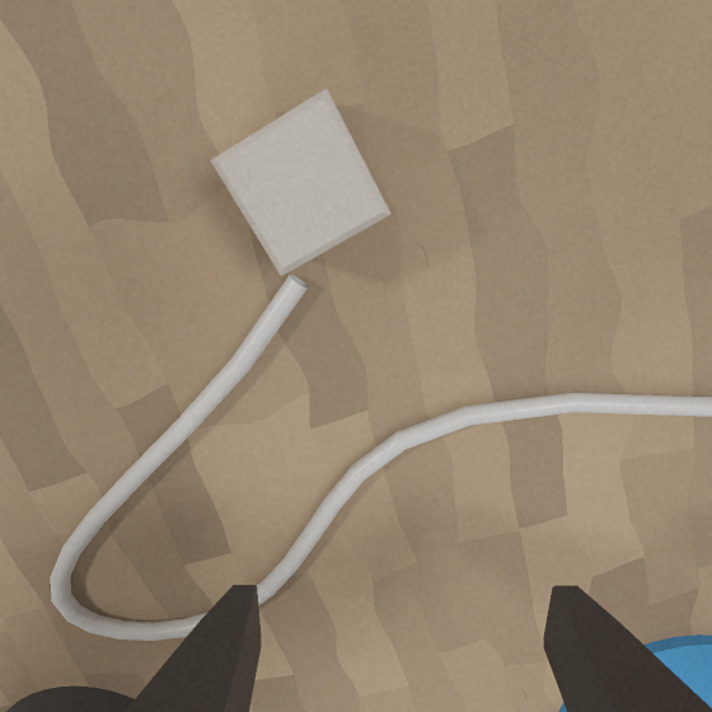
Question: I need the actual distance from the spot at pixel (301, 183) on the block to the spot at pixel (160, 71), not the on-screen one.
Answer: 49 mm

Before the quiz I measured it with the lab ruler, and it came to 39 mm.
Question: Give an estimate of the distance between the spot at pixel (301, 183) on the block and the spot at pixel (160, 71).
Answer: 39 mm

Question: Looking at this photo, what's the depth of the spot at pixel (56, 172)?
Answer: 102 mm

